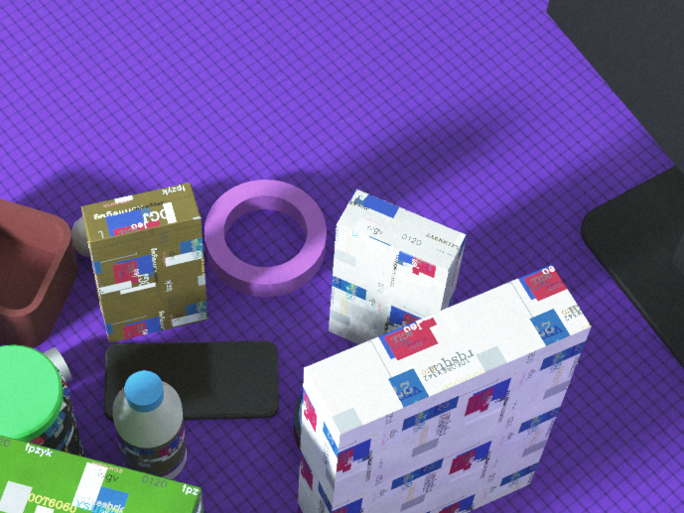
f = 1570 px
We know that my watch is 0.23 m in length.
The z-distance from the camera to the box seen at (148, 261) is 1.29 m.
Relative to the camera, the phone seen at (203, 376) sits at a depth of 1.37 m.
